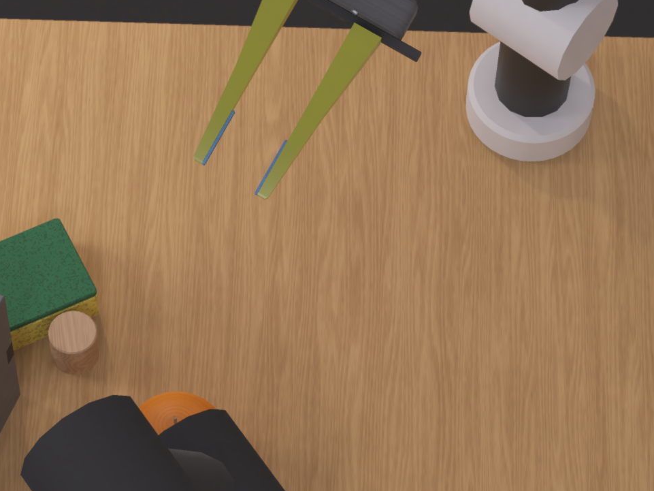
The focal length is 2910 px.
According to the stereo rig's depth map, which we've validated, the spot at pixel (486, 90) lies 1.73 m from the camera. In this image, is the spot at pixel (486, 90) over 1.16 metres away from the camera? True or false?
True

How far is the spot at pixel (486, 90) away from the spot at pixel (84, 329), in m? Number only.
0.28

